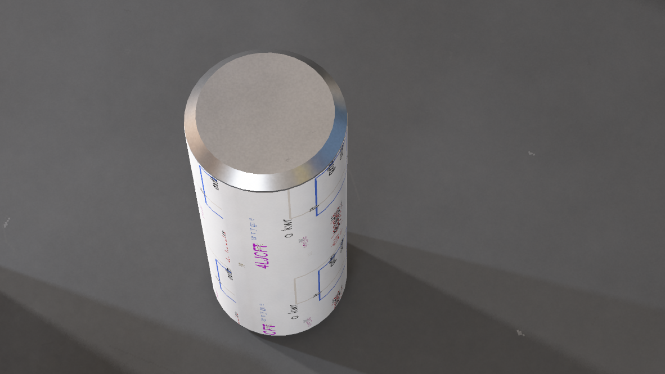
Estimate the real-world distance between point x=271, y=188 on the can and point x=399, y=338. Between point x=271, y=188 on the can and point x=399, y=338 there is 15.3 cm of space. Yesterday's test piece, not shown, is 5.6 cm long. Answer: 15.3 cm
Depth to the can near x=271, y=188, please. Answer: Approximately 56.6 cm
